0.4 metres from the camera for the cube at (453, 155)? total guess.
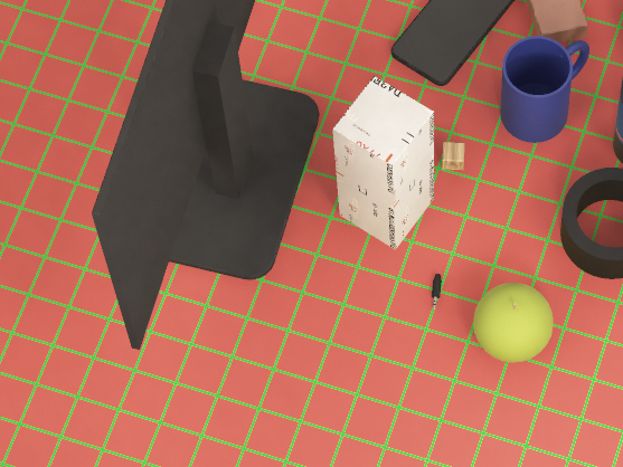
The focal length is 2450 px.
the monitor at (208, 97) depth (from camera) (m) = 2.4
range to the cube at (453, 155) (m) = 2.5
